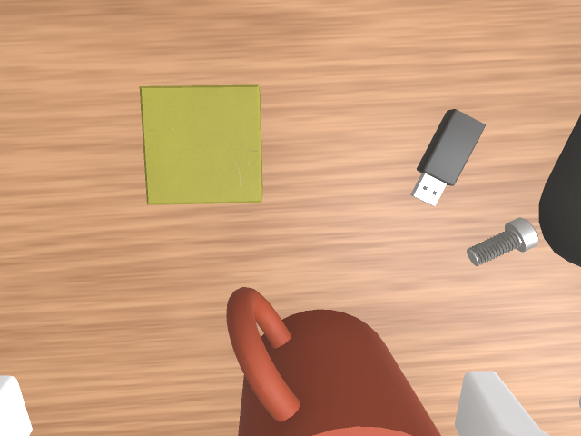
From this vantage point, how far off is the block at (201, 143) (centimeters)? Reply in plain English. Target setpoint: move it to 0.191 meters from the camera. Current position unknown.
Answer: Its depth is about 16.4cm.
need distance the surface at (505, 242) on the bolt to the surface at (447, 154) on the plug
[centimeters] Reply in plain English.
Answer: About 5.1cm.
